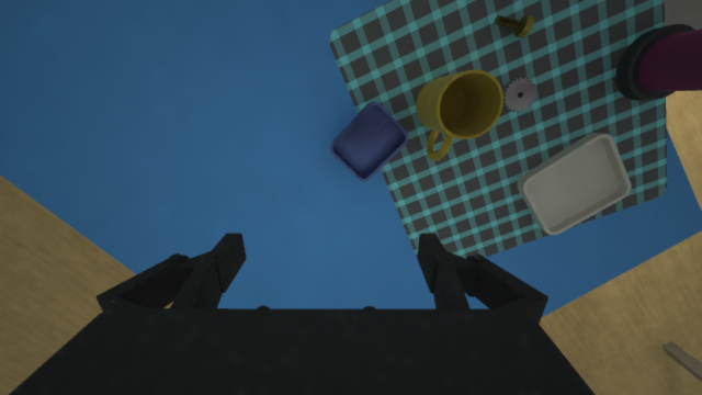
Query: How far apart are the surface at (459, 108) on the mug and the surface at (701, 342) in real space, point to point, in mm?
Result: approx 2377 mm
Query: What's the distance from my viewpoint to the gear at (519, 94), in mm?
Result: About 370 mm.
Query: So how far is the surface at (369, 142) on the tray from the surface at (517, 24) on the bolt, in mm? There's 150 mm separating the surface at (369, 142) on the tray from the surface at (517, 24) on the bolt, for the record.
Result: I get 150 mm.
